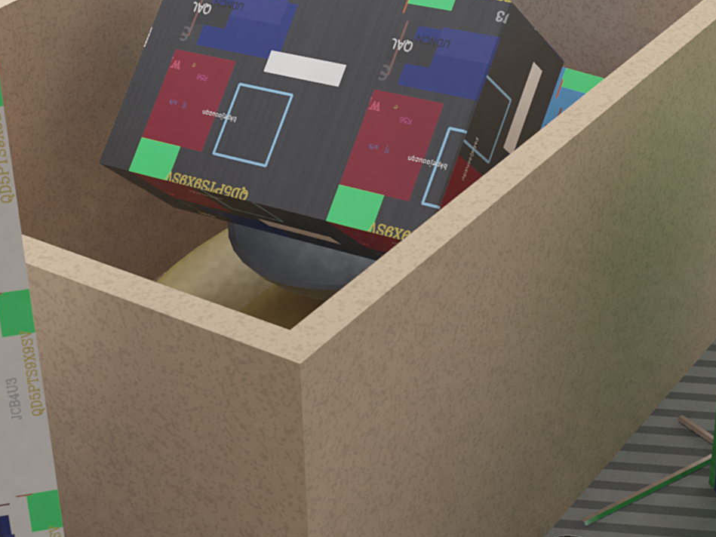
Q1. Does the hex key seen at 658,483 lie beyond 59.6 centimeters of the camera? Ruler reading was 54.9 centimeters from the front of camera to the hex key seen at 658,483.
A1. no

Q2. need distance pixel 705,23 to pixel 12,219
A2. 27.4 centimeters

